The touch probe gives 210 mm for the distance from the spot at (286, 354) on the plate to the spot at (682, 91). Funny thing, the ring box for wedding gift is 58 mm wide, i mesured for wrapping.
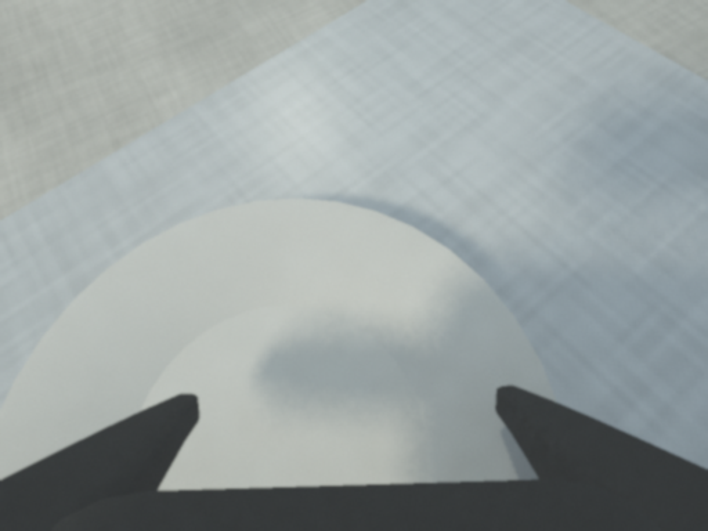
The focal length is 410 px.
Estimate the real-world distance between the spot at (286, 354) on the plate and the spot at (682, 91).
210 mm
